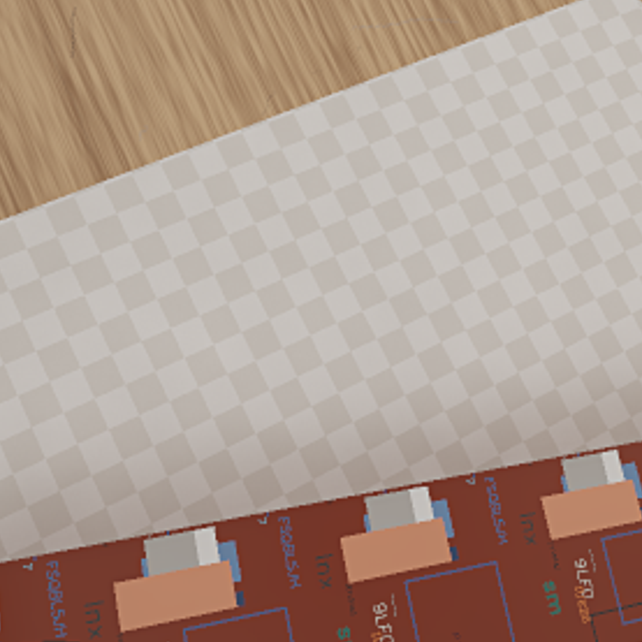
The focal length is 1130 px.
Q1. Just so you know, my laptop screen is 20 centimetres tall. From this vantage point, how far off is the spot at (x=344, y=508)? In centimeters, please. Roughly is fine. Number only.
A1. 27

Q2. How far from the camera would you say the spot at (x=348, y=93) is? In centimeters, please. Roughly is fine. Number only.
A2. 32

